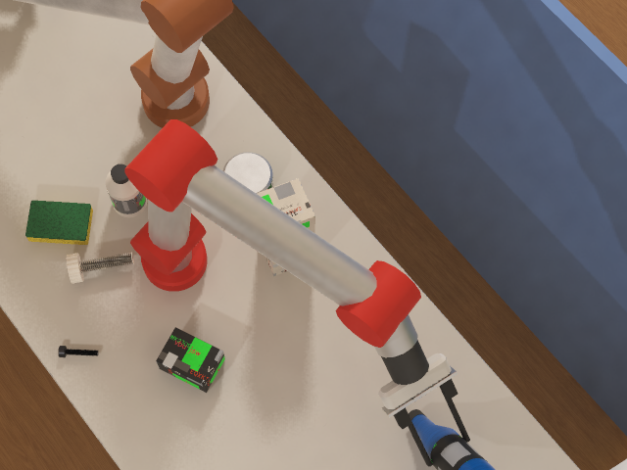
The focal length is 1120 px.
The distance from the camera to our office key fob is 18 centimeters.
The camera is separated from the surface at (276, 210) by 146 centimeters.
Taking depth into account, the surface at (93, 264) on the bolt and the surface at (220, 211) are 47 centimeters apart.
